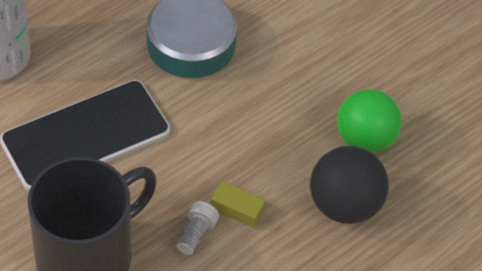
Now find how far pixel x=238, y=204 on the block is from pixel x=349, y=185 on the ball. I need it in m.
Roughly 0.1 metres.
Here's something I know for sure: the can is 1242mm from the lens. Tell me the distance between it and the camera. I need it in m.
That's 1.242 metres.
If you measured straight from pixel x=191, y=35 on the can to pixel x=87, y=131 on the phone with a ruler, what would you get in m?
Straight line: 0.135 metres.
